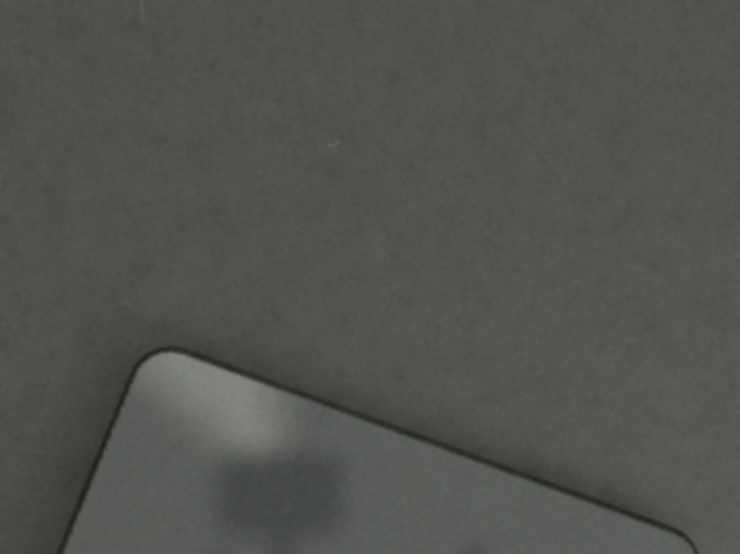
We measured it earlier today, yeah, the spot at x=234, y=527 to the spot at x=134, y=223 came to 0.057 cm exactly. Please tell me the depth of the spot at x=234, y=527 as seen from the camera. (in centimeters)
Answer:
Roughly 22 cm.
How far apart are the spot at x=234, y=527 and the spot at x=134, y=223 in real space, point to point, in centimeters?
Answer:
Roughly 8 cm. The 0.057 cm figure must have the wrong number or unit.
